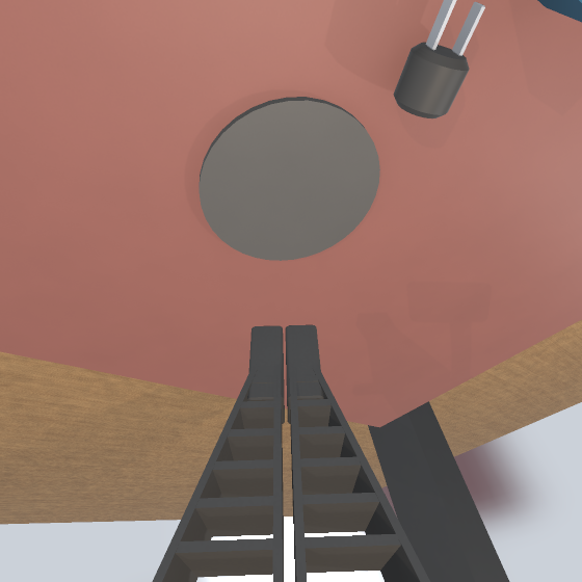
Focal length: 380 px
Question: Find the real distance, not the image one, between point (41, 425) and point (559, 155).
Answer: Approximately 262.4 centimetres.

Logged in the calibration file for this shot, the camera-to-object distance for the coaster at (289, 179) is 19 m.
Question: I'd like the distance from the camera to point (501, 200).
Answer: Approximately 23.7 centimetres.

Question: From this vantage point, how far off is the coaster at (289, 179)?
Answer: I think there's been a mix-up: it looks like 19.4 centimetres, not 19 m.

